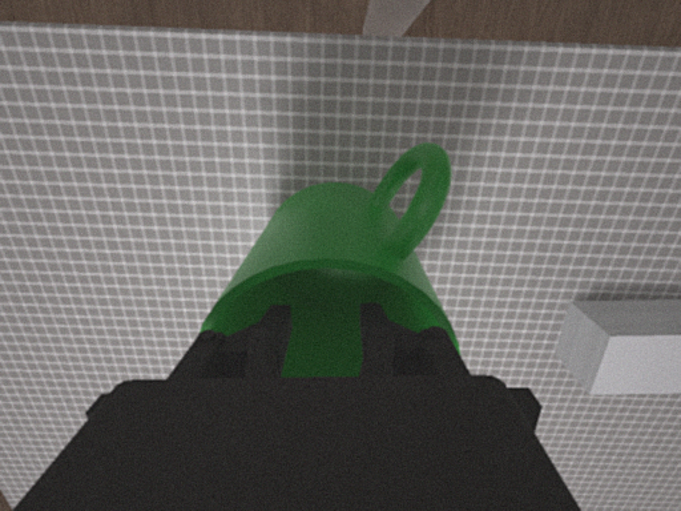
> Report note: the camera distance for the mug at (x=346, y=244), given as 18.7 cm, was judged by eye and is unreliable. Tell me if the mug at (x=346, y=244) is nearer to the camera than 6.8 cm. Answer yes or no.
No.
